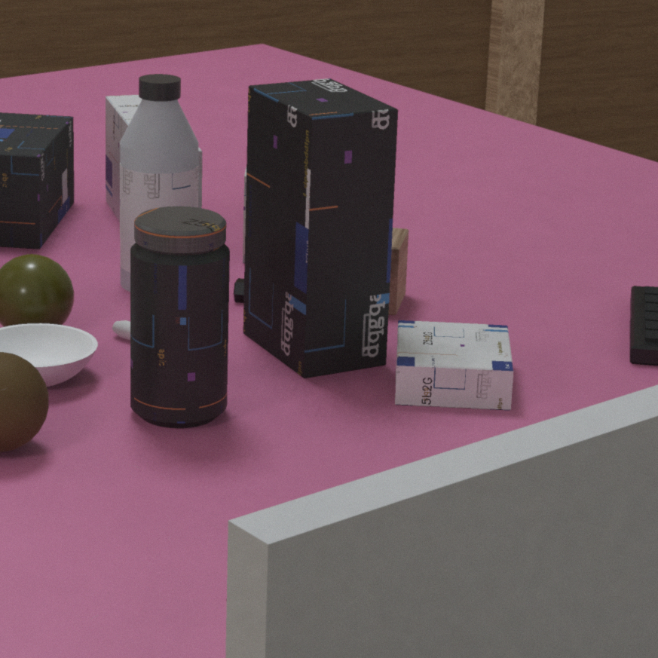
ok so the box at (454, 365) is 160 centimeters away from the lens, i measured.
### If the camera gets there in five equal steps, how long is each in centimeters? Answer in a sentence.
It works out to 32 cm.

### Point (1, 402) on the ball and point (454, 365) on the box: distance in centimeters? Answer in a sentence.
It comes to 37.6 cm.

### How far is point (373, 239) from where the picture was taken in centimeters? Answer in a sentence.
It's 164.7 cm away.

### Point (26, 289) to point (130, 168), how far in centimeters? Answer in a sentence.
It comes to 18.6 cm.

